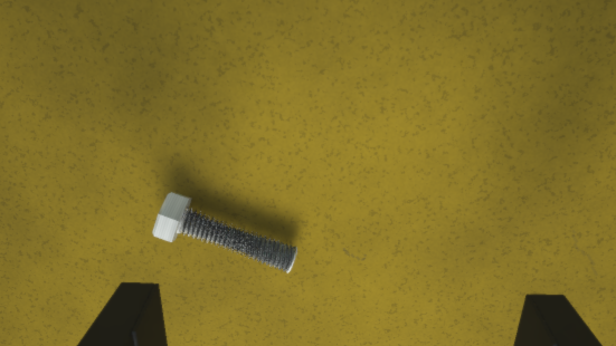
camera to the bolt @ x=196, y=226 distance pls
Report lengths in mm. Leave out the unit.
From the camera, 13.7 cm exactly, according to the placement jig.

137

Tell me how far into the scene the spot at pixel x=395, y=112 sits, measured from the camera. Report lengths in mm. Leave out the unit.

128

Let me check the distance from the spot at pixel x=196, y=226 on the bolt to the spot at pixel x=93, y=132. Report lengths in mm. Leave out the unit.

38

